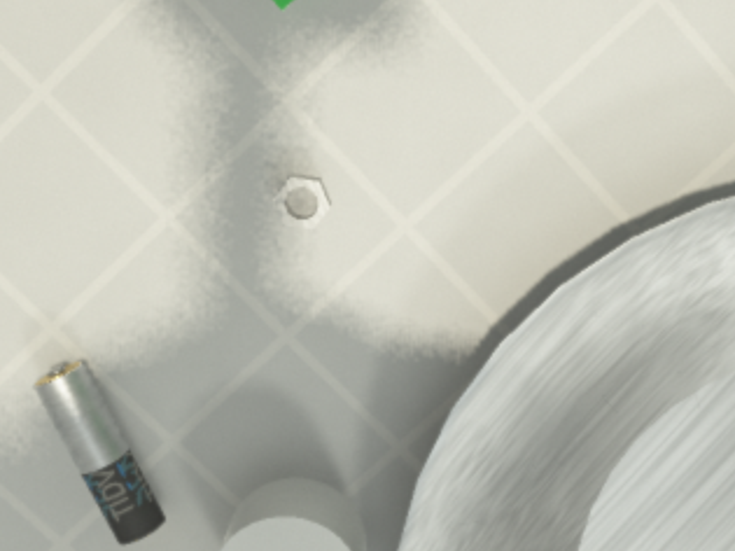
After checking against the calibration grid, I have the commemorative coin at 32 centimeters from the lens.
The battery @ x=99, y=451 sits 33 centimeters from the camera.
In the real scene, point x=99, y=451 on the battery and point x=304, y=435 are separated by 5 centimeters, point to point.
